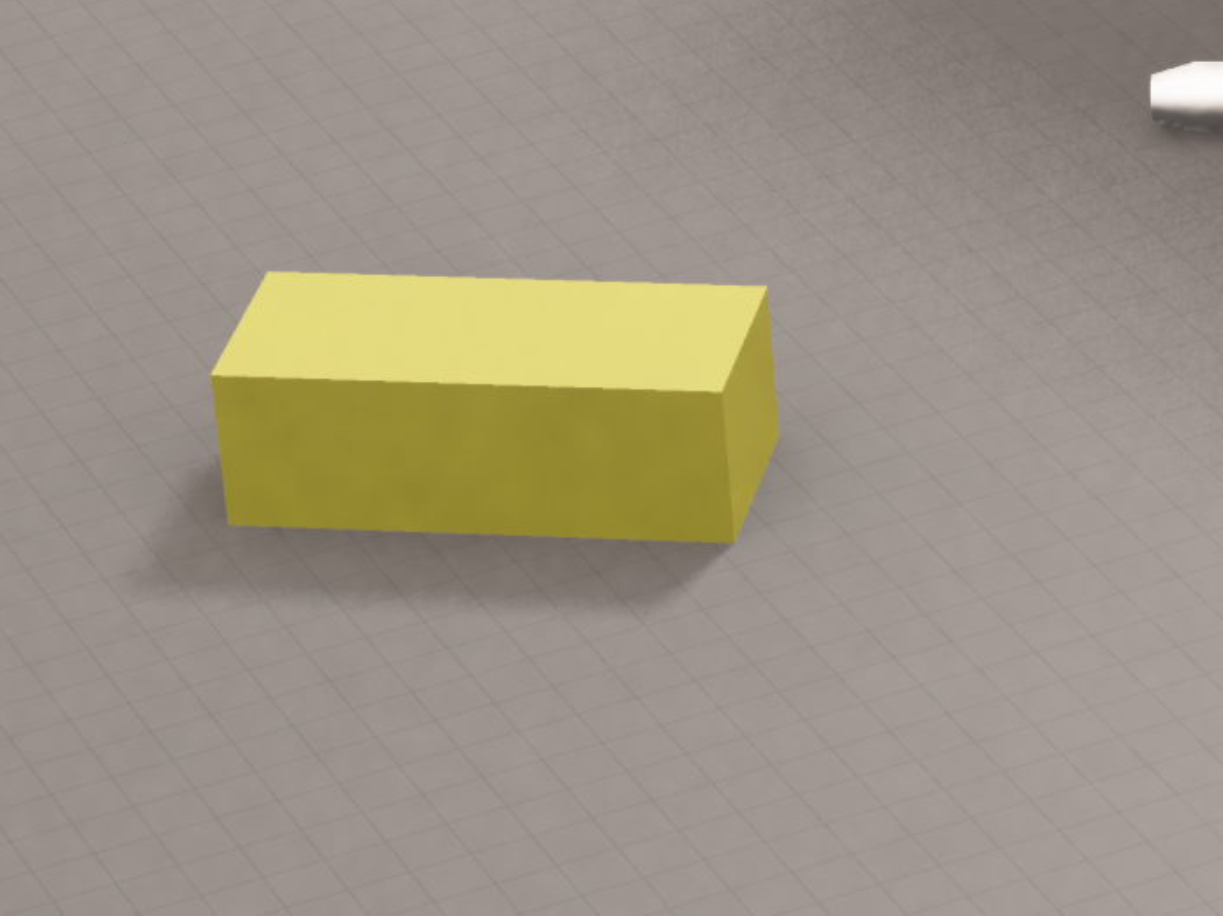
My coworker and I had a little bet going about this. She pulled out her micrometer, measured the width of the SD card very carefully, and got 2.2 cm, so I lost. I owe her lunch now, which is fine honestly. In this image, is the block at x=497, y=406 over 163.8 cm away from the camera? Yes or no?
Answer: No
